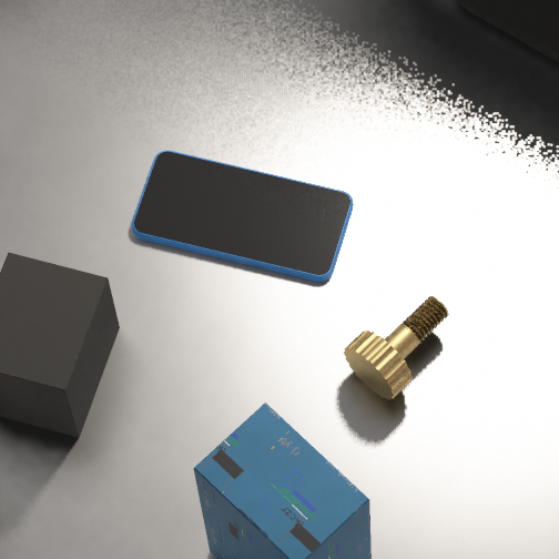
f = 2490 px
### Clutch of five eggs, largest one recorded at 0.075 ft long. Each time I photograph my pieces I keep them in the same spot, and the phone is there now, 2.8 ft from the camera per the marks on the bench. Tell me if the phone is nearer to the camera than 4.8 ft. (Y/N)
Y.

